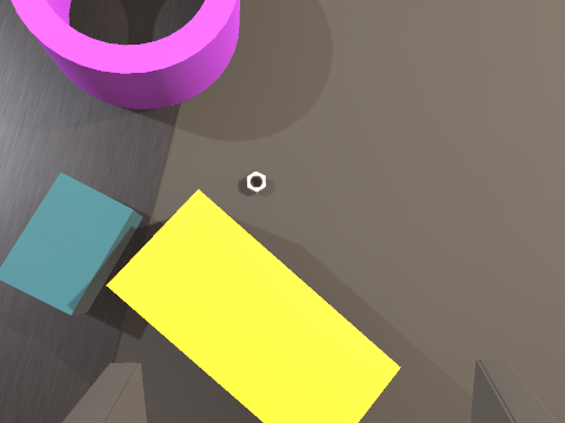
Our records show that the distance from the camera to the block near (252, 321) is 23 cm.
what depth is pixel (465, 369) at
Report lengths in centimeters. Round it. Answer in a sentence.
The z-distance from the camera to pixel (465, 369) is 29 cm.
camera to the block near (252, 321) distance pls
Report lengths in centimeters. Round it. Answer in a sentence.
Relative to the camera, the block near (252, 321) sits at a depth of 23 cm.
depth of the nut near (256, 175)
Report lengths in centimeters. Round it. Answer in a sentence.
The nut near (256, 175) sits 29 cm from the camera.
